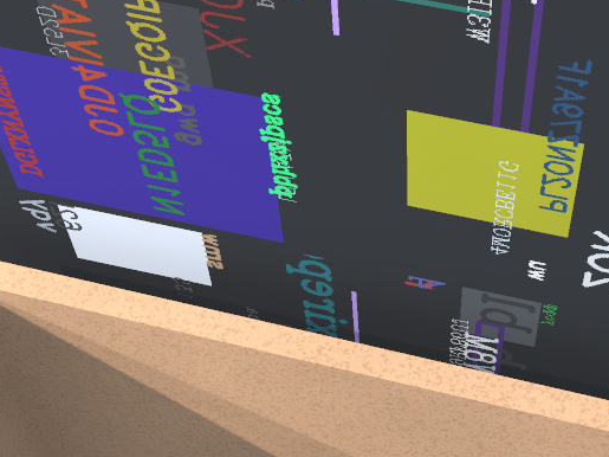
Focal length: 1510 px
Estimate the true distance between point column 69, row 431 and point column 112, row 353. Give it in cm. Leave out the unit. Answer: 6.2
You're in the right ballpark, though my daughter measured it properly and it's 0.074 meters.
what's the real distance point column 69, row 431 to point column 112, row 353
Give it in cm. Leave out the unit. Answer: 7.4
